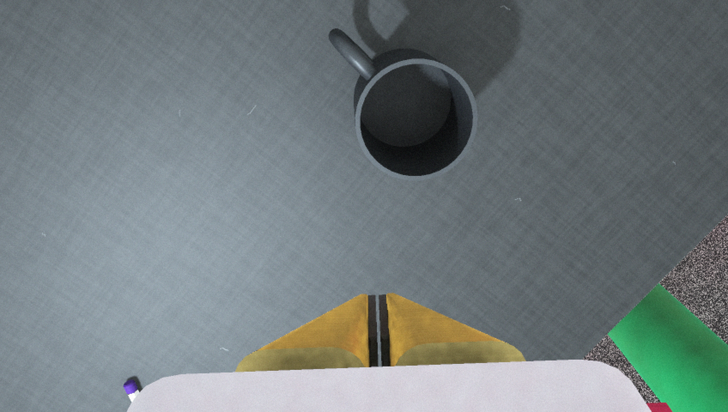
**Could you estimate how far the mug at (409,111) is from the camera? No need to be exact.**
About 48cm.

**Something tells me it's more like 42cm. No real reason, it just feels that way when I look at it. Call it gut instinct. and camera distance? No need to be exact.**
About 48cm.

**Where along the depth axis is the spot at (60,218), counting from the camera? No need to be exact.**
About 50cm.

